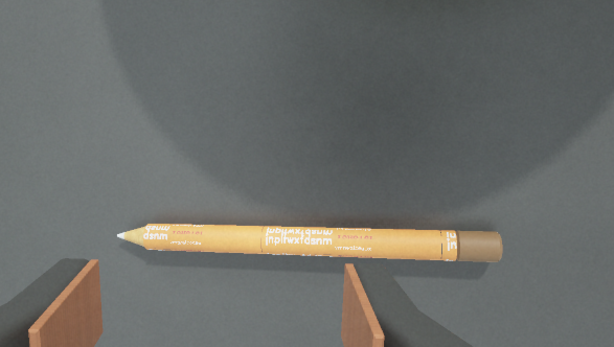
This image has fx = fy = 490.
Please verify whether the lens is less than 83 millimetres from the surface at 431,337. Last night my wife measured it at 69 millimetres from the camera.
yes
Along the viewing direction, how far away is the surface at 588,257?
138 millimetres
